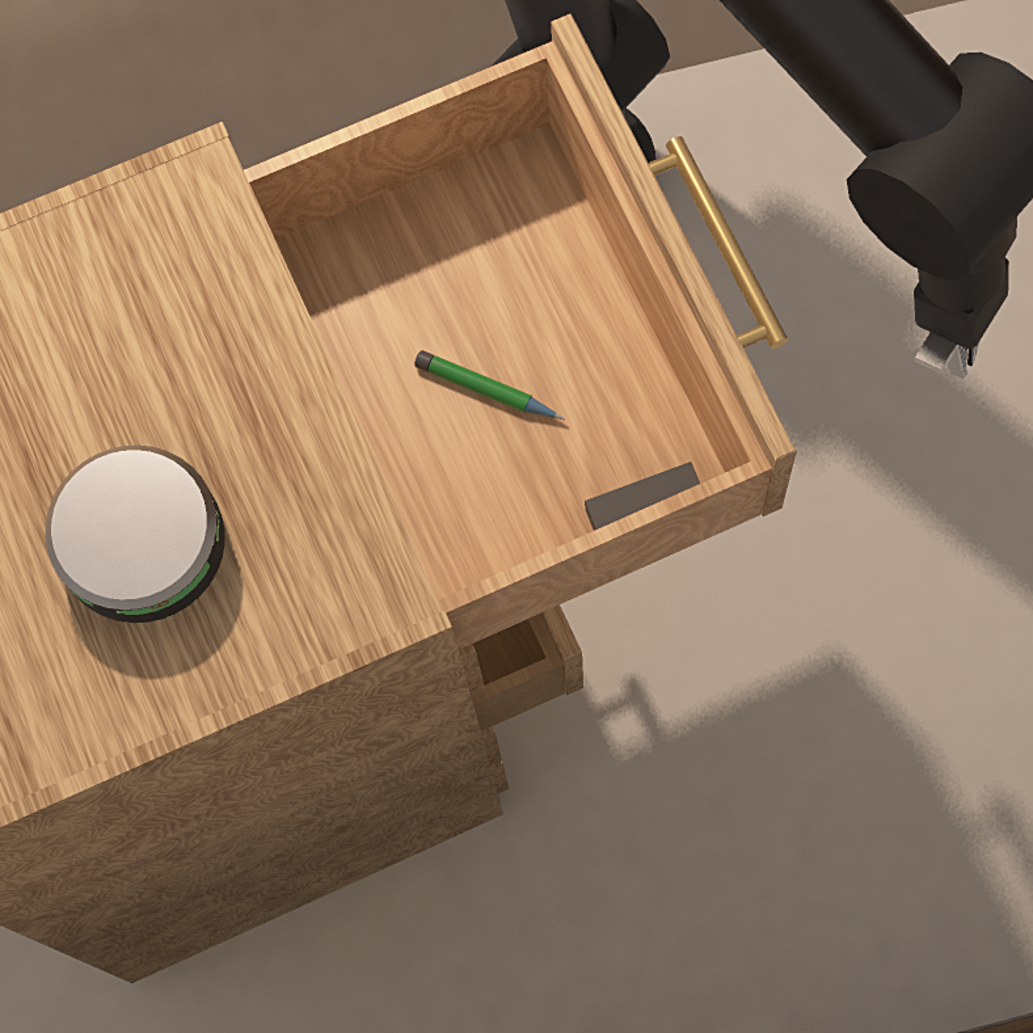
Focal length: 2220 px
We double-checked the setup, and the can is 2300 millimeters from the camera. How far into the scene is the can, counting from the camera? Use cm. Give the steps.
Distance from the camera = 230.0 cm (as stated)
There's nothing to calculate: the depth is 230.0 cm.
